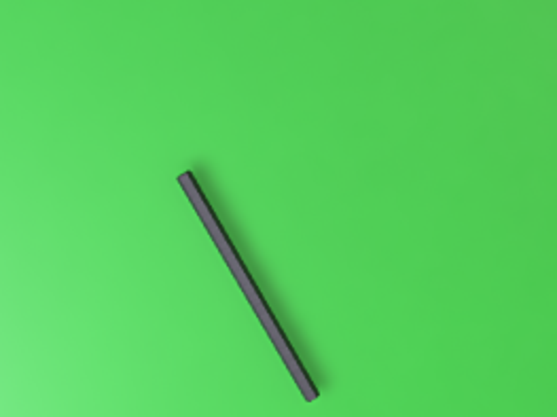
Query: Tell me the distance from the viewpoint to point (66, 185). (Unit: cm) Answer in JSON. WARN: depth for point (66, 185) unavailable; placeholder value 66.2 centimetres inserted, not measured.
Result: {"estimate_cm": 35.1}
